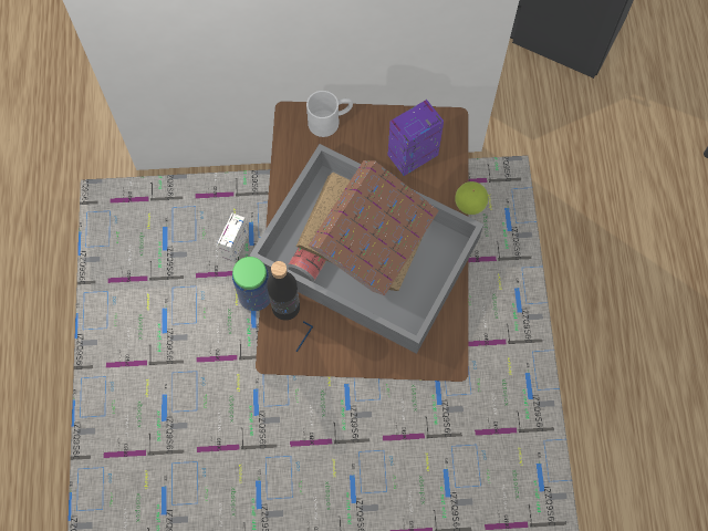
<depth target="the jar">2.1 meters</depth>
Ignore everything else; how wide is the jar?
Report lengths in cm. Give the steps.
Depth ~ 210.0 cm, as given
Edge pixels: (235, 284), (267, 283)
Span in the image = sqrt((267 - 235)**2 + (284 - 283)**2) = 32 px
Focal length ~ 1040 px
True span = depth * span in the image / focal length = 210.0 * 32 / 1040 = 6.5 cm
